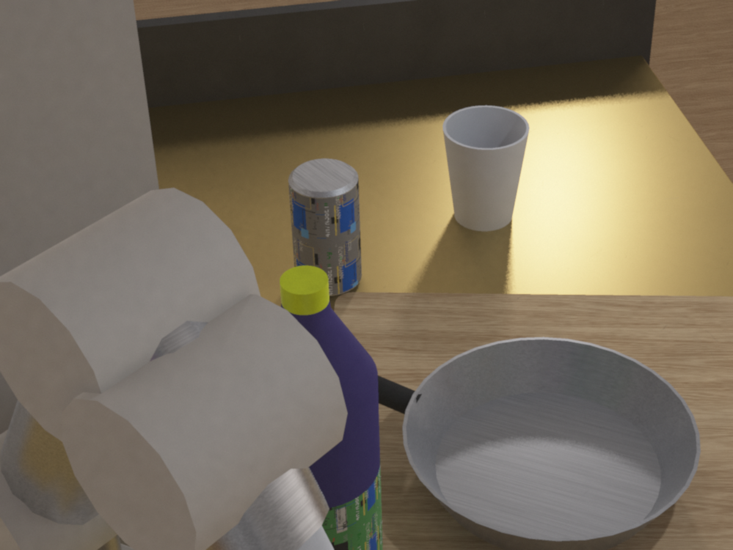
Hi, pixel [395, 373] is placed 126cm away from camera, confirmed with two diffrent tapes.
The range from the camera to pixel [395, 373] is 126cm.
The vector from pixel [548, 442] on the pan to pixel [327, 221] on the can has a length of 30cm.
